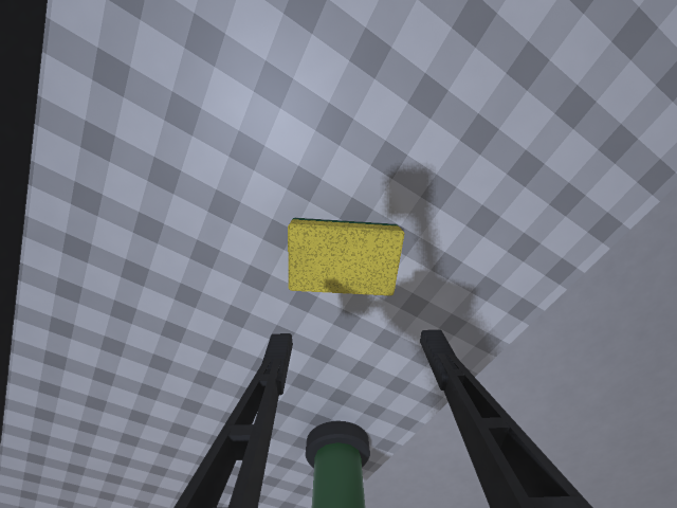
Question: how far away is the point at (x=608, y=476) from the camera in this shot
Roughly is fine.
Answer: ~1.48 m

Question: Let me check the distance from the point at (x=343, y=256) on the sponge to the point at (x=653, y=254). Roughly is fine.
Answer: ~1.37 m

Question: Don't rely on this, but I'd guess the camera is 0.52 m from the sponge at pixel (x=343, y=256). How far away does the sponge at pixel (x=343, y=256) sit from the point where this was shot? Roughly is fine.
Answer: ~0.22 m

